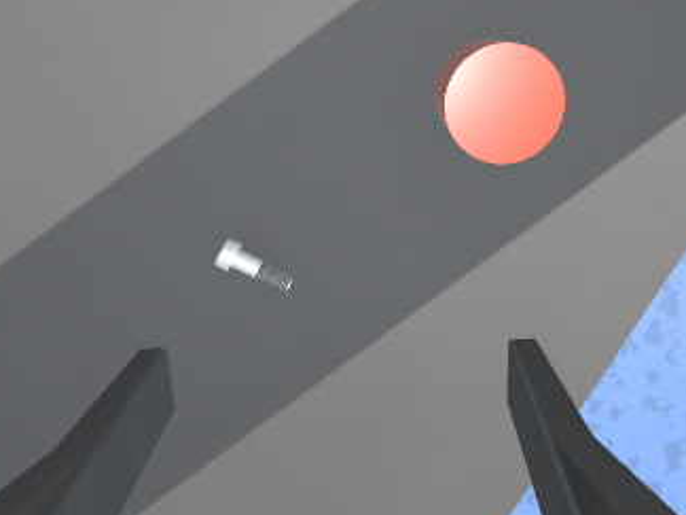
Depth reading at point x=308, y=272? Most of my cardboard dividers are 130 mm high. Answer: ~206 mm
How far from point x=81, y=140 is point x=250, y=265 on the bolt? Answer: ~63 mm
